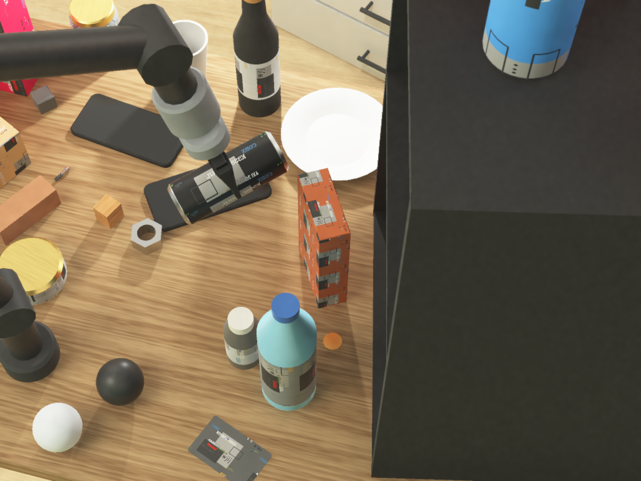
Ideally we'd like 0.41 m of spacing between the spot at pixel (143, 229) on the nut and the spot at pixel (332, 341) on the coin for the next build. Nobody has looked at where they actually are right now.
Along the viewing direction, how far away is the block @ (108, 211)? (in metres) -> About 1.416 m
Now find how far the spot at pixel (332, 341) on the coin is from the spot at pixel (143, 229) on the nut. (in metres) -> About 0.292 m
